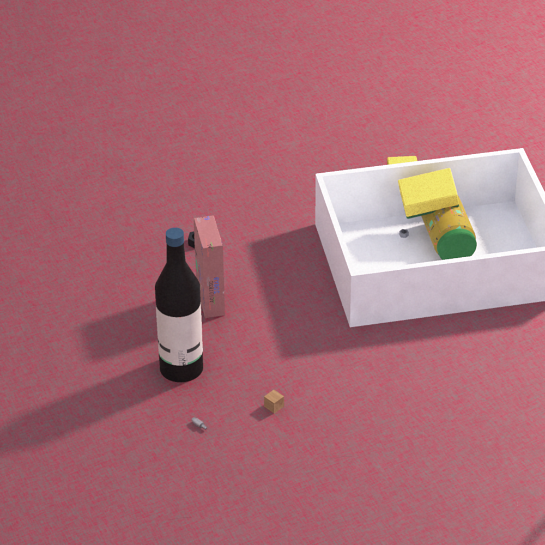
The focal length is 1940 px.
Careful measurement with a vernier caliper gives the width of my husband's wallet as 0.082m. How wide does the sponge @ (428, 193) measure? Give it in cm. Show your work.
Distance ~ 356.5 cm
Edges: (401, 199), (455, 187)
Size in pixels = sqrt((455 - 401)**2 + (199 - 187)**2) = 55 px
Real size = distance * size in pixels / focal length = 356.5 * 55 / 1940 = 10.1 cm
